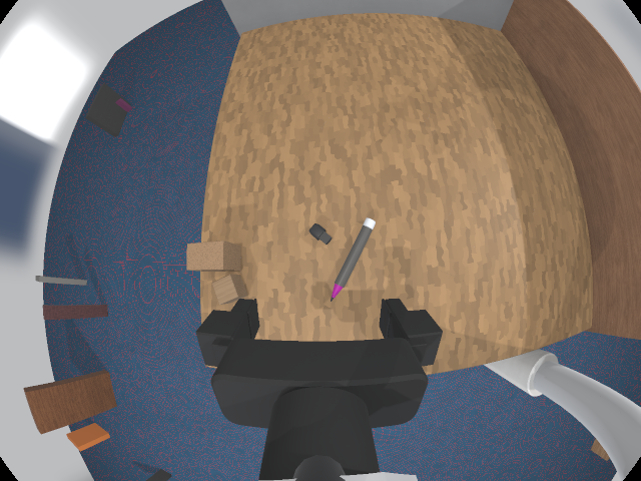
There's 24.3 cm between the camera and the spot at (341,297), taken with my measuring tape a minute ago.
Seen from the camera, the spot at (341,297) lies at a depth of 24.3 cm.
